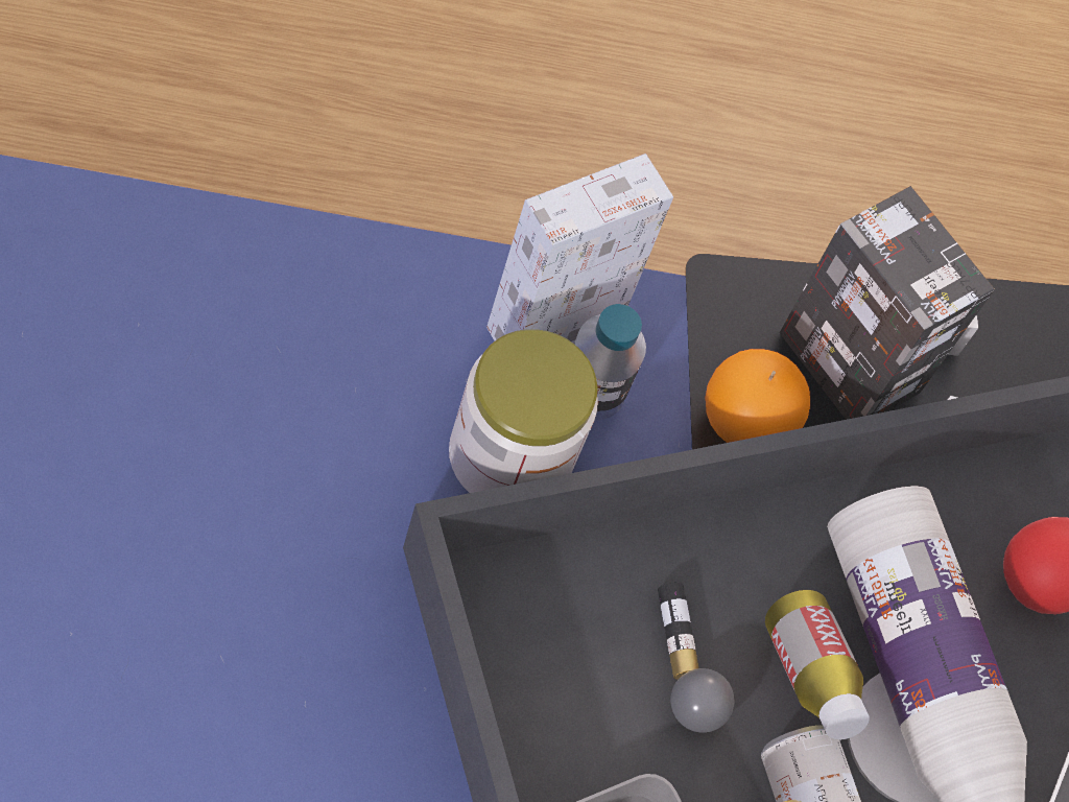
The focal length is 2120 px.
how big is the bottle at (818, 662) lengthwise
0.11 meters, roughly.
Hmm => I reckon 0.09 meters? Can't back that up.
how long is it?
I'd say 0.11 meters.
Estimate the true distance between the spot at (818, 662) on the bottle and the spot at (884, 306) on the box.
About 0.25 meters.
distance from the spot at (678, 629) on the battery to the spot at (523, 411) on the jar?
They're about 0.19 meters apart.
